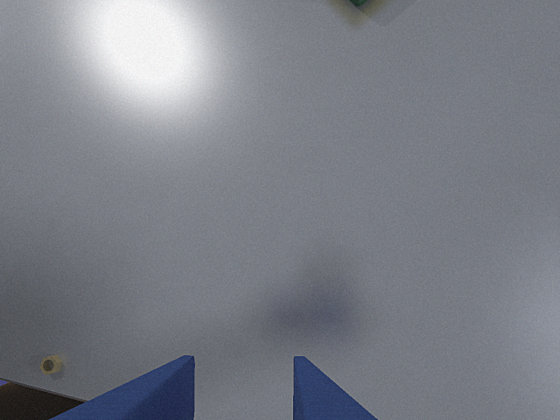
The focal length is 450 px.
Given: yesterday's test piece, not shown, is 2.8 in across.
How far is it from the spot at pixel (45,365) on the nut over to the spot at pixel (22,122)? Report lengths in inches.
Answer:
About 5.9 in.
